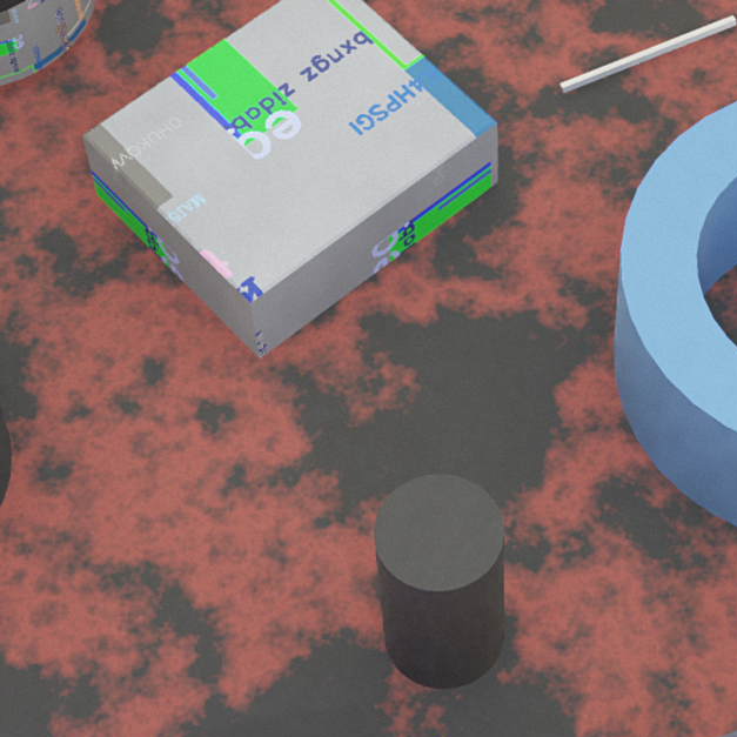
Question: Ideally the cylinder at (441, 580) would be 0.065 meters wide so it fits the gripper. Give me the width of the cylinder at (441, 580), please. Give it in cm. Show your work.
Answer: Distance ≈ 59.0 cm
Edges: (379, 581), (503, 581)
Size in the image = 503 - 379 = 124 px
Focal length ≈ 2480 px
Actual size = distance · size in the image / focal length = 59.0 · 124 / 2480 = 3.0 cm
